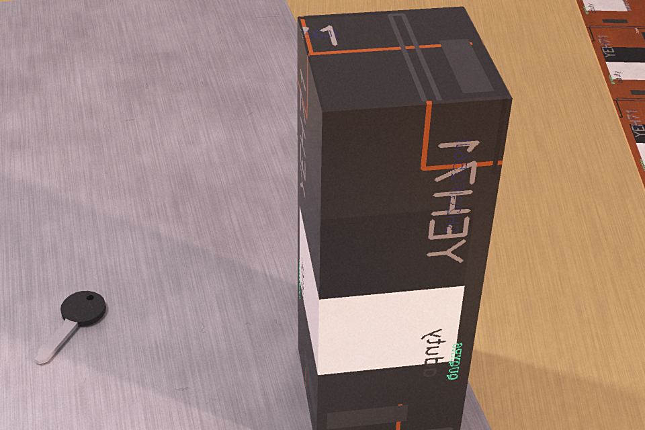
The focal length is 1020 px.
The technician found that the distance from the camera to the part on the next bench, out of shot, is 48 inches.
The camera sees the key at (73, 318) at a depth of 20.5 inches.
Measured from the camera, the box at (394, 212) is 14.9 inches away.
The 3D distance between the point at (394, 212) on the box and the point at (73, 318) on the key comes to 8.6 inches.
